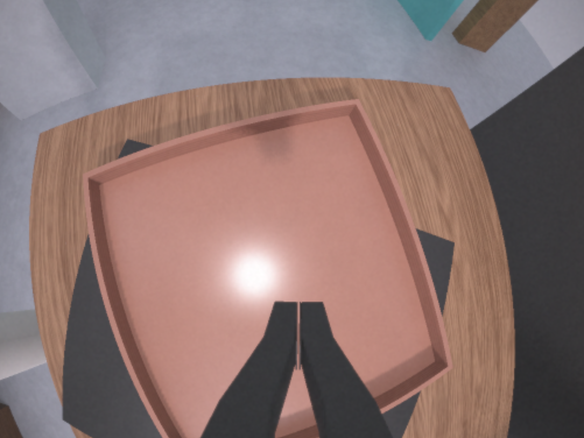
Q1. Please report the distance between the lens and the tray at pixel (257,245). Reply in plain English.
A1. The depth is 210mm.

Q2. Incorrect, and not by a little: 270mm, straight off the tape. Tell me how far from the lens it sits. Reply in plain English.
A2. That's 270mm.

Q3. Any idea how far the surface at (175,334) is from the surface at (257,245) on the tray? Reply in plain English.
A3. It comes to 131mm.

